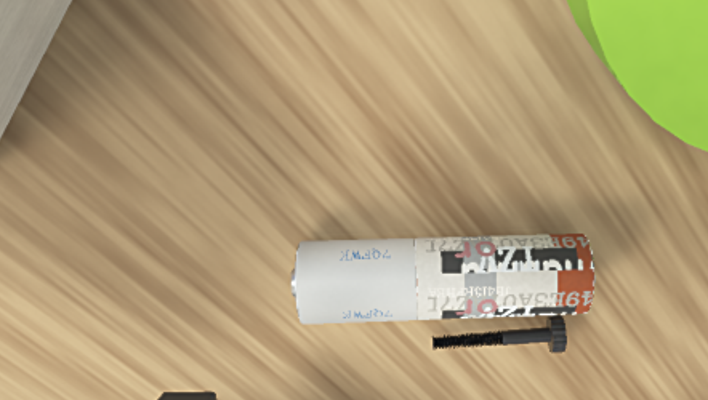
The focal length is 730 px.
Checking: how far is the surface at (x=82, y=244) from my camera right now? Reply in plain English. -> The depth of the surface at (x=82, y=244) is 5.3 inches.
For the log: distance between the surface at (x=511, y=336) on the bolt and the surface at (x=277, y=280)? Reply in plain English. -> As the crow flies, the surface at (x=511, y=336) on the bolt to the surface at (x=277, y=280) is 1.8 inches.
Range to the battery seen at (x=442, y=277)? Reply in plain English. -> Seen from the camera, the battery seen at (x=442, y=277) lies at a depth of 4.7 inches.
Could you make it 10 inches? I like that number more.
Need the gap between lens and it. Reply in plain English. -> The distance from the camera to the battery seen at (x=442, y=277) is 4.7 inches.
